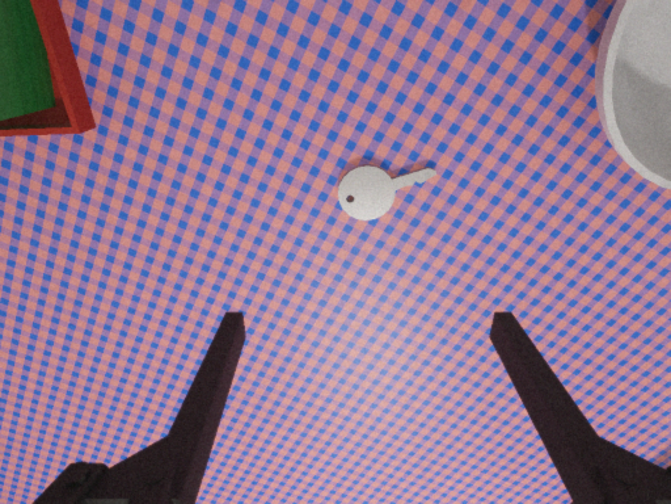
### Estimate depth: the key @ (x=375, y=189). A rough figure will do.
20 centimetres

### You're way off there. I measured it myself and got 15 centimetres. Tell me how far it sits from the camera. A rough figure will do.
15 centimetres

